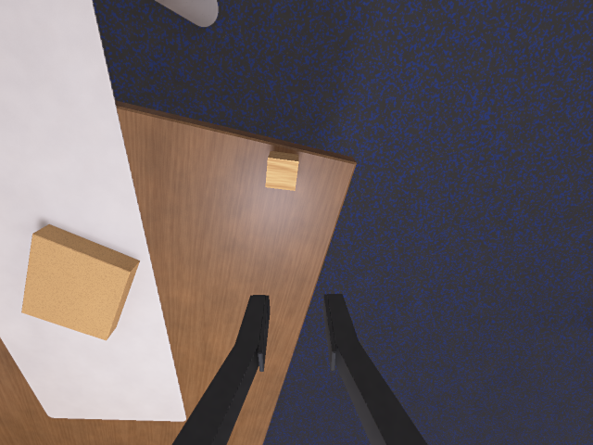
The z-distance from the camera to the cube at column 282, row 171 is 26 centimetres.
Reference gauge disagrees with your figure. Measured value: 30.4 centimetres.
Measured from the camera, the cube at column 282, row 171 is 30.4 centimetres away.
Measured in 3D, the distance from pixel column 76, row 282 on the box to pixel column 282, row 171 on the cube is 32.5 centimetres.
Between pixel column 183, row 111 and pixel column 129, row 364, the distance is 84.9 centimetres.
